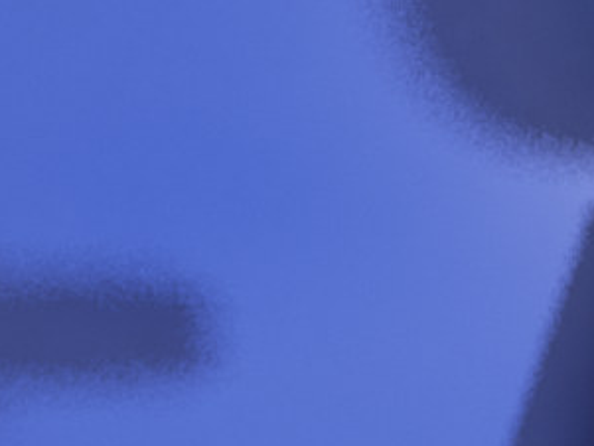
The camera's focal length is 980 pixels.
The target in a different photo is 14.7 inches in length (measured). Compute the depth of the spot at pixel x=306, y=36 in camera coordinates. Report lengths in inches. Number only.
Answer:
7.8
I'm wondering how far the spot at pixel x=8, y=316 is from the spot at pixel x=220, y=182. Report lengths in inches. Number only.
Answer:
2.2
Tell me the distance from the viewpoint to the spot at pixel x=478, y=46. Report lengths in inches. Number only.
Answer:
7.8
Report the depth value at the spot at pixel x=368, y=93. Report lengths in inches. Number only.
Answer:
7.9
